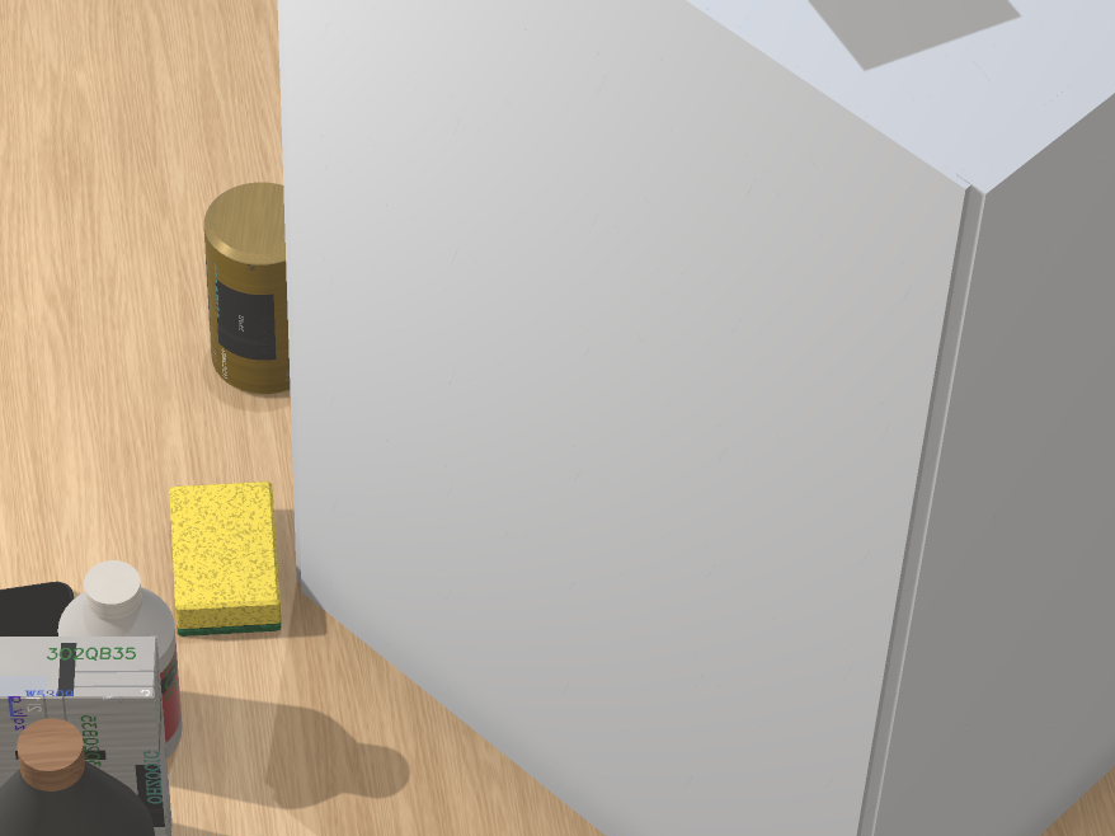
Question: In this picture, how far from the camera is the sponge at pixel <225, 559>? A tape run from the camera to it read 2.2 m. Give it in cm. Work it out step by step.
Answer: Depth ≈ 220.0 cm (as stated)
There's nothing to calculate: the depth is 220.0 cm.
